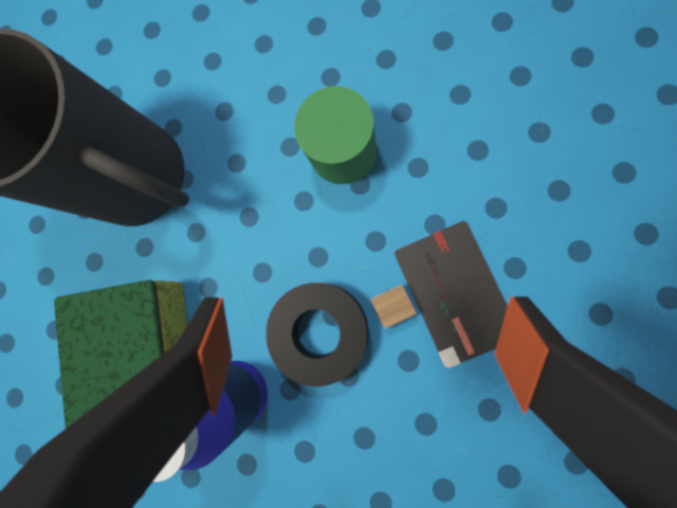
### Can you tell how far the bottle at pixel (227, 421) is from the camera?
8.4 in.

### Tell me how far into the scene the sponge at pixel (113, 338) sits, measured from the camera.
10.2 in.

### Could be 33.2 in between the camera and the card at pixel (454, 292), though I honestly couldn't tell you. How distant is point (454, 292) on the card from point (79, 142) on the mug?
9.3 in.

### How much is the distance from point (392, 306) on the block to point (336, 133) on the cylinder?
4.5 in.

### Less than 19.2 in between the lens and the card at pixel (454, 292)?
Yep.

